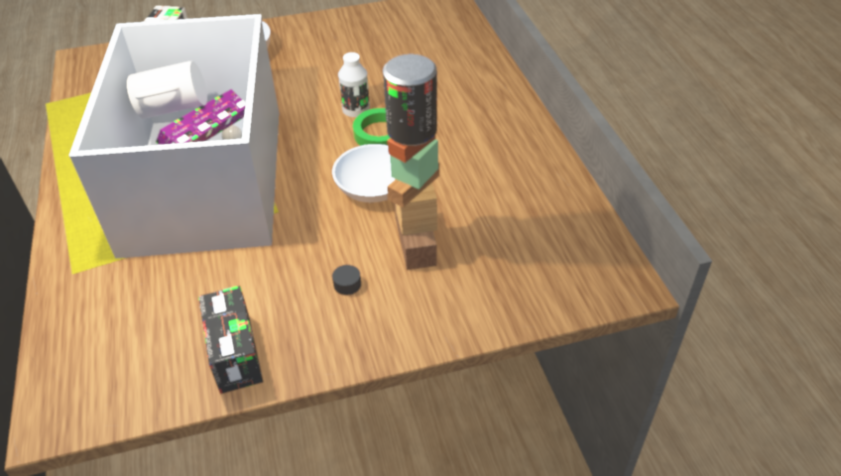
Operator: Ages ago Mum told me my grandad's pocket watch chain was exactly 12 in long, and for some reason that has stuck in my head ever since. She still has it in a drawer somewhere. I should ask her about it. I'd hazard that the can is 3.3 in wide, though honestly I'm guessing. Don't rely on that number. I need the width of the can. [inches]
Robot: 2.8 in
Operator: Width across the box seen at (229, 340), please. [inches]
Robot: 2.5 in
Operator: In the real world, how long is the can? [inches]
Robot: 4.9 in
